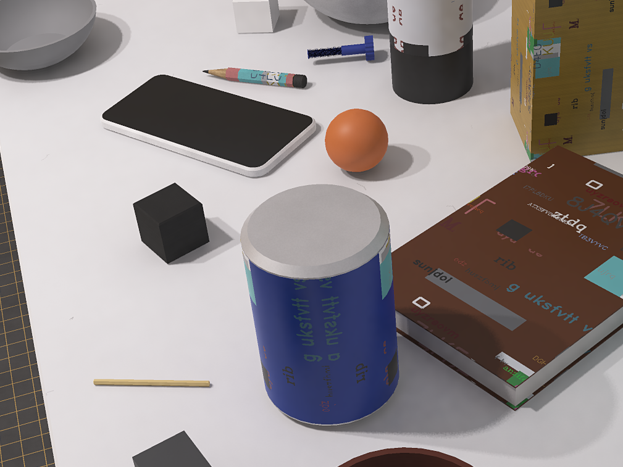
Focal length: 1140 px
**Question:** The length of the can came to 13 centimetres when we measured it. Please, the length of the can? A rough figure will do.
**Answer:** 13 centimetres

